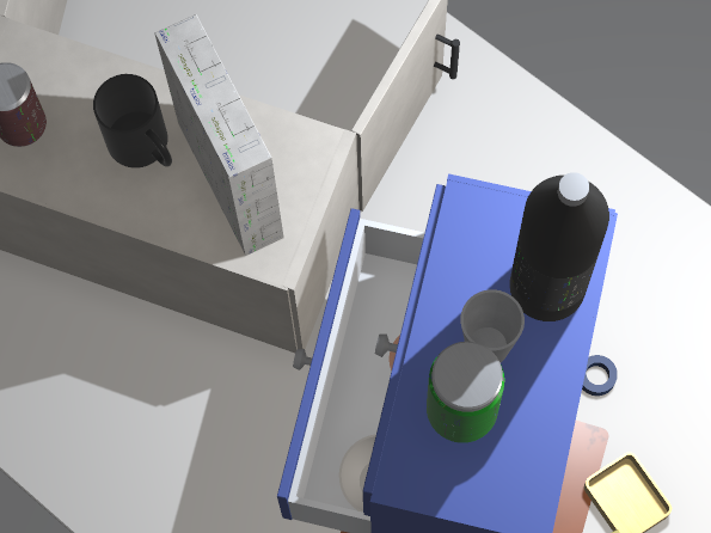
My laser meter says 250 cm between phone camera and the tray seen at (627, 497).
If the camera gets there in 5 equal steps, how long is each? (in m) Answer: 0.5 m
